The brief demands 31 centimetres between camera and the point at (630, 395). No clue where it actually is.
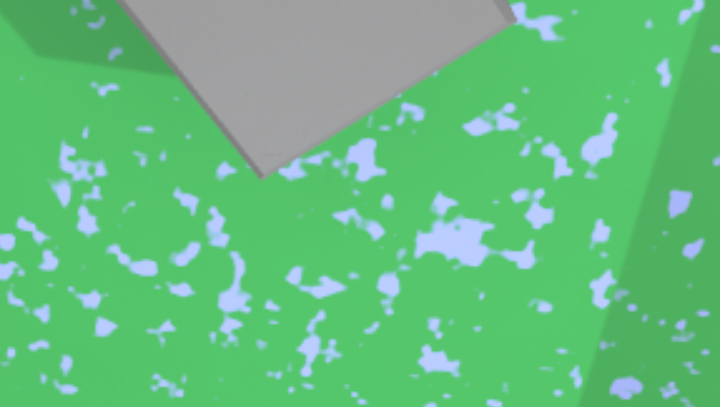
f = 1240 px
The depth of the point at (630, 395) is 25.7 centimetres.
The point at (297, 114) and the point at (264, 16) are 1.6 centimetres apart.
